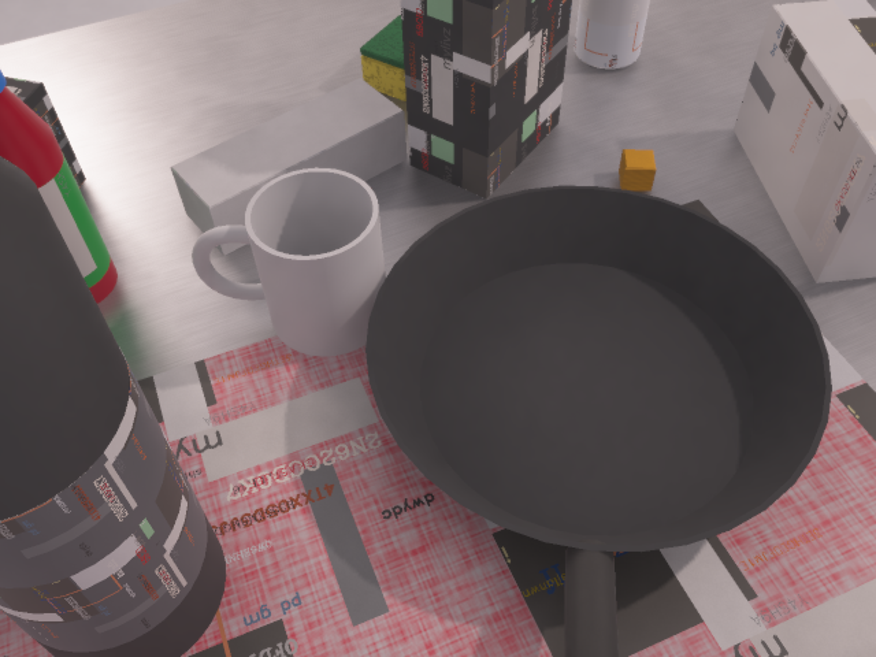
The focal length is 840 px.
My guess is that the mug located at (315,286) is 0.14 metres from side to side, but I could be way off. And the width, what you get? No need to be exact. 0.09 metres
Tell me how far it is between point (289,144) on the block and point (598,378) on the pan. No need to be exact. 0.25 metres
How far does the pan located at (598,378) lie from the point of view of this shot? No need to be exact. 0.47 metres
